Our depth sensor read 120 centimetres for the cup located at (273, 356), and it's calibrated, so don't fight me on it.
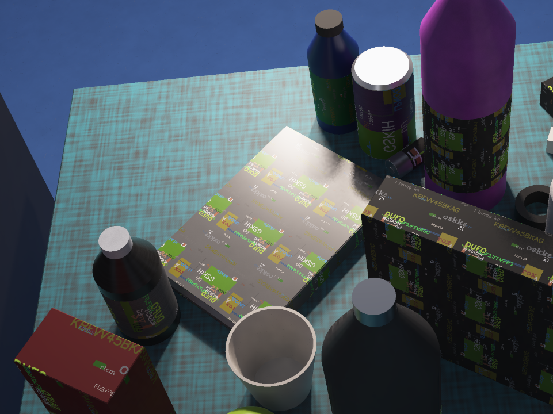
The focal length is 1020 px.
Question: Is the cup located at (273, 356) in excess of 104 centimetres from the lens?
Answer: yes

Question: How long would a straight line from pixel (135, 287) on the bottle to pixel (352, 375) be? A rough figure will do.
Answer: 37 centimetres

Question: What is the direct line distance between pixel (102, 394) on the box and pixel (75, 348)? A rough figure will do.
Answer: 6 centimetres

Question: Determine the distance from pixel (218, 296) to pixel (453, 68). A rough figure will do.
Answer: 39 centimetres

